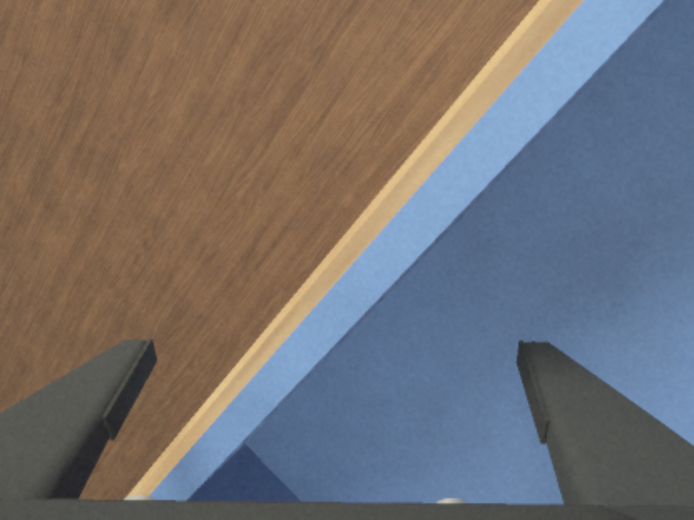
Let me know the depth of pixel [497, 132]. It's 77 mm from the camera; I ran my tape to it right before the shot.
77 mm.
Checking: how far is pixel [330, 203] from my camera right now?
879 mm.
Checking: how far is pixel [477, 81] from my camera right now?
112 mm.
